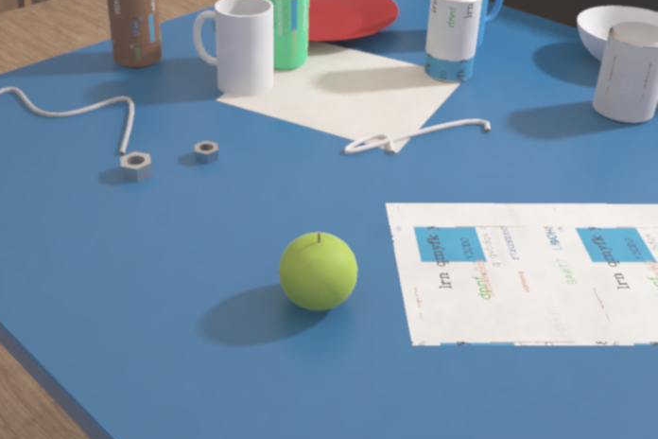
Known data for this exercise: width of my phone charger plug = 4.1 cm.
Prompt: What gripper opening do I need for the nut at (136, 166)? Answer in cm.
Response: 3.1 cm

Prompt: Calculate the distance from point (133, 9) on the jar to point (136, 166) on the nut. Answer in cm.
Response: 28.9 cm

